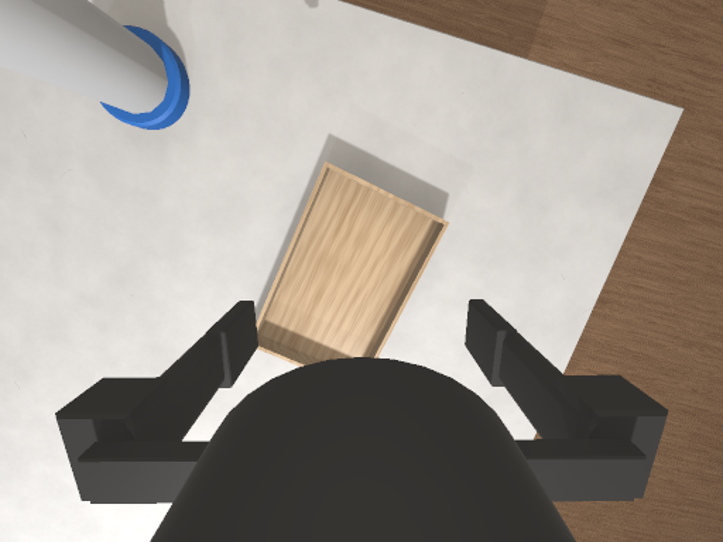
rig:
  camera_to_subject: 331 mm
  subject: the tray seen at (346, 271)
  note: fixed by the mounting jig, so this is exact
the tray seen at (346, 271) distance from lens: 331 mm
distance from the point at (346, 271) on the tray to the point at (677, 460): 1819 mm
